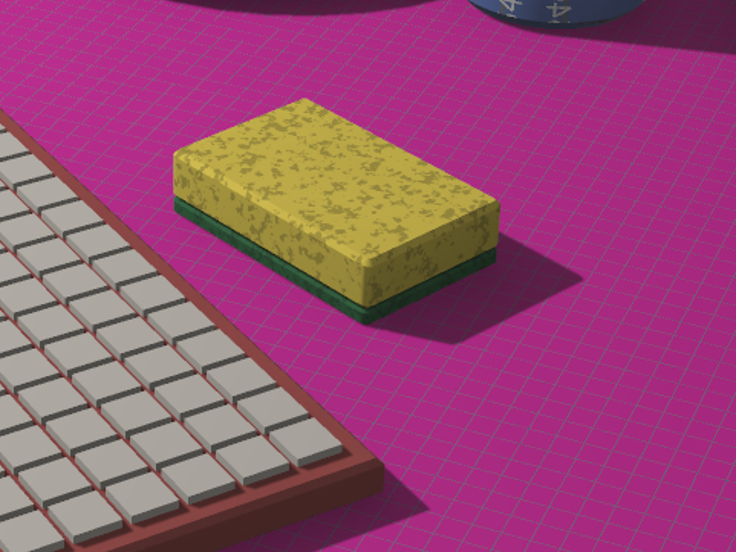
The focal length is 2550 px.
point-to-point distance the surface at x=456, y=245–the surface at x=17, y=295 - 153 mm.
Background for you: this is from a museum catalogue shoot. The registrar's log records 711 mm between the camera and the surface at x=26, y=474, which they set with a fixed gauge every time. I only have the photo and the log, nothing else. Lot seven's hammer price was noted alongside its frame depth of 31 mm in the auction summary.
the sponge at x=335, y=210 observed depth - 827 mm.
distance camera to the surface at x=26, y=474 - 711 mm.
